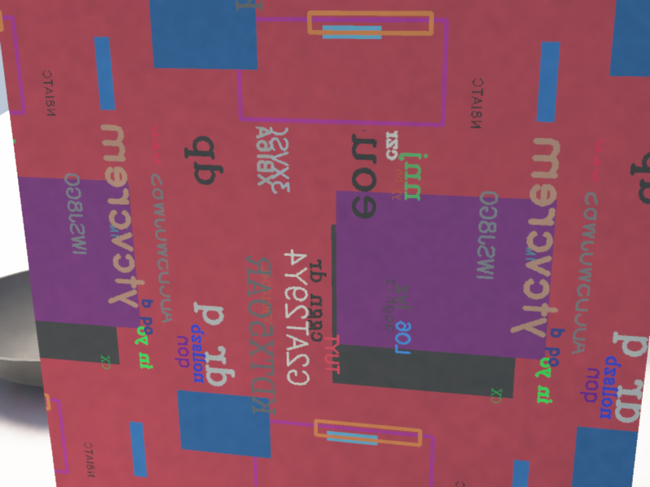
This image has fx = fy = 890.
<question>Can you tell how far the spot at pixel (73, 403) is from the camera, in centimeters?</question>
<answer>34.3 cm</answer>
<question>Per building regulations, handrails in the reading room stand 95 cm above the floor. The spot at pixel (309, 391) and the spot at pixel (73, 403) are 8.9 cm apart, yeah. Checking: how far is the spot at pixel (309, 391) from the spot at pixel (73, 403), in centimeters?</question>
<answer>8.9 cm</answer>
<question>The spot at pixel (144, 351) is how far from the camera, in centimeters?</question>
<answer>31 cm</answer>
